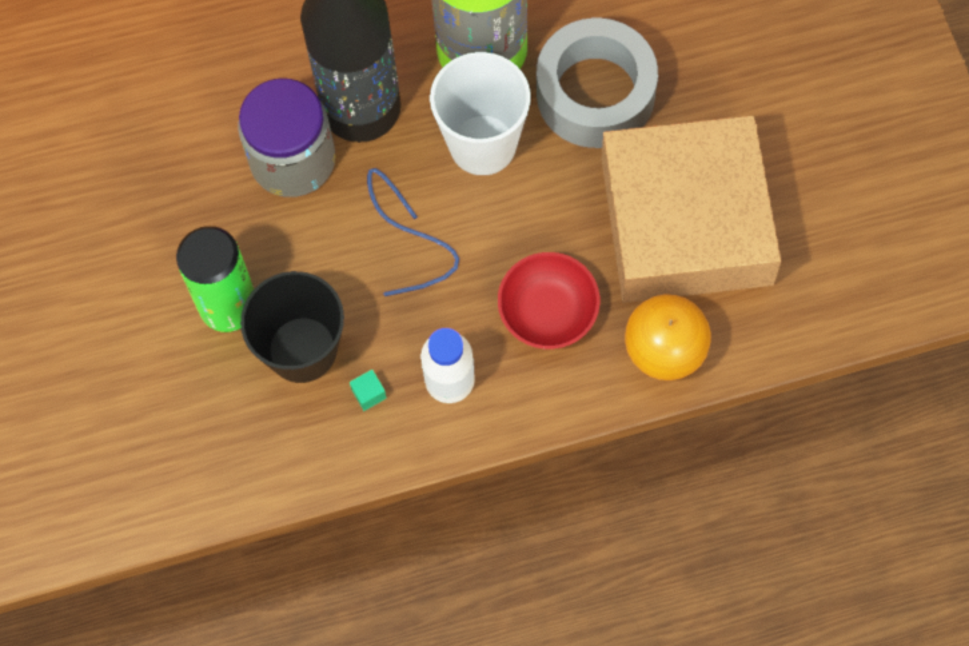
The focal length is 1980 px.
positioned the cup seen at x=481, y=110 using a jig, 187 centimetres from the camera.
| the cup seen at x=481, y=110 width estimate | 8 centimetres |
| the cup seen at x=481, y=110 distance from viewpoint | 187 centimetres |
